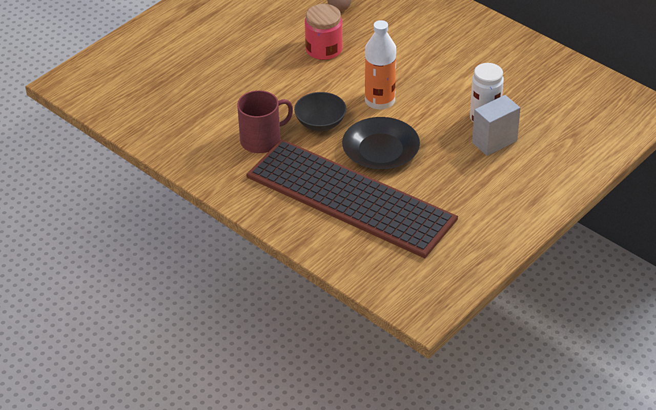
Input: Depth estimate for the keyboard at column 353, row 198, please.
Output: 3.07m from the camera.
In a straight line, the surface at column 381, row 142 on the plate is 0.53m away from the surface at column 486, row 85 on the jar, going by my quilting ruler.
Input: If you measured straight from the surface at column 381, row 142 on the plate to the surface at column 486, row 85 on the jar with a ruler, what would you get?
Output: It comes to 0.53m.
